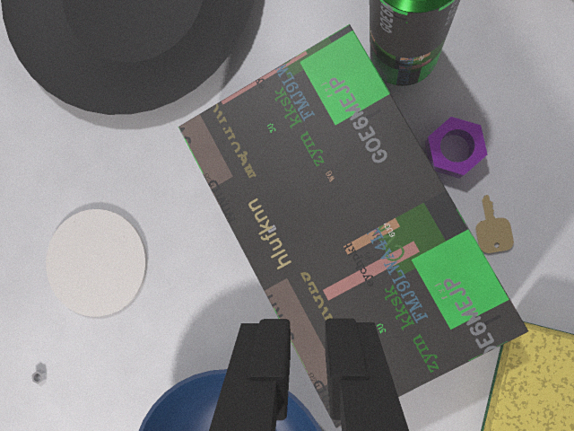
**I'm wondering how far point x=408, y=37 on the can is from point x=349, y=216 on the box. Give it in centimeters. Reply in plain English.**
I get 11.5 cm.

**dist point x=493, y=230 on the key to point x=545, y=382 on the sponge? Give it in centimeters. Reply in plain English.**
roughly 11.1 cm

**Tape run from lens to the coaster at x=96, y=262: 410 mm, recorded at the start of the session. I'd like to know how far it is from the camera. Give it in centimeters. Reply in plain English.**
That's given as 41 cm.

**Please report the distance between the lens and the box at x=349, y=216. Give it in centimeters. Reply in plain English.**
It's 31.2 cm away.

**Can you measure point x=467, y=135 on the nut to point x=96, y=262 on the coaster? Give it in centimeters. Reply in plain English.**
It comes to 31.4 cm.

